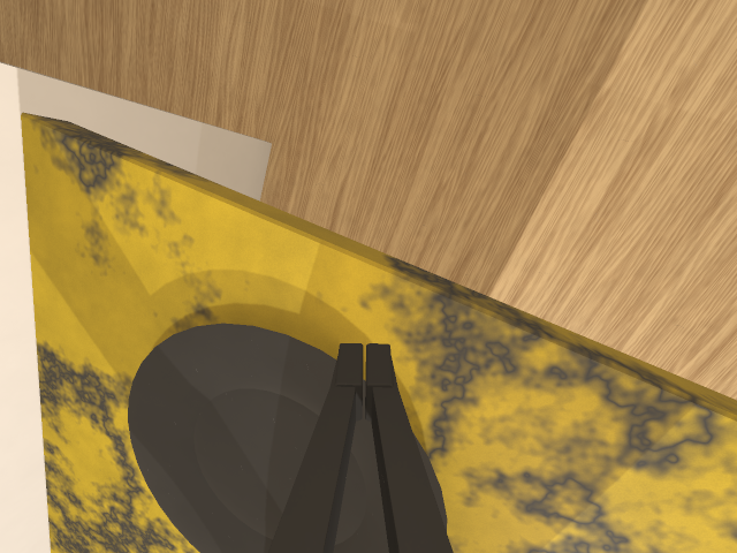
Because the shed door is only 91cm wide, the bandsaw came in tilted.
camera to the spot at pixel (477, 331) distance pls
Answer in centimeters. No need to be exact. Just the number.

15

